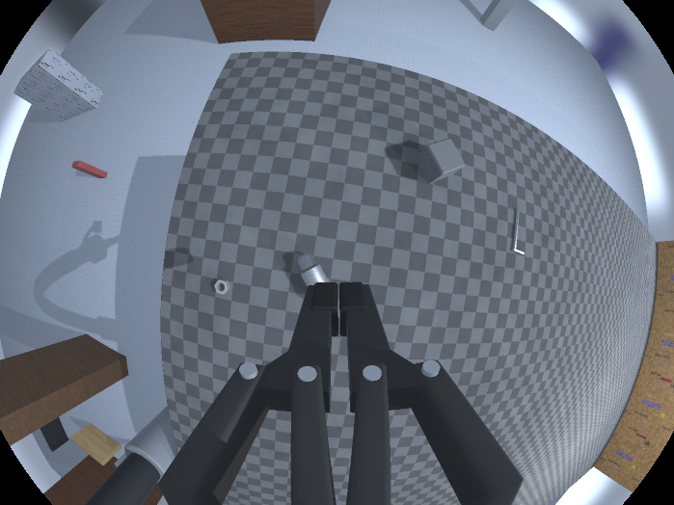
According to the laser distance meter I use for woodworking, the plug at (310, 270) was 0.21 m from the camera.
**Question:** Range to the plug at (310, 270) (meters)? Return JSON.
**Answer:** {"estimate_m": 0.21}

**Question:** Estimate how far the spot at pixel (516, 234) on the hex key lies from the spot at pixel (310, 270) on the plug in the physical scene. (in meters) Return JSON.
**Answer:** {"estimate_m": 0.259}

